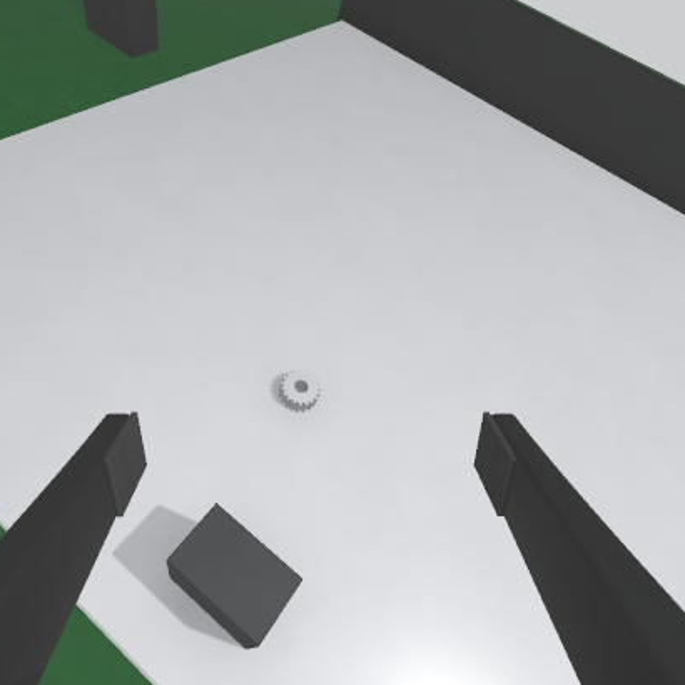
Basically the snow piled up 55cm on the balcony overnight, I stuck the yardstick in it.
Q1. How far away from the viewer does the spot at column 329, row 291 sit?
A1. 51.8cm

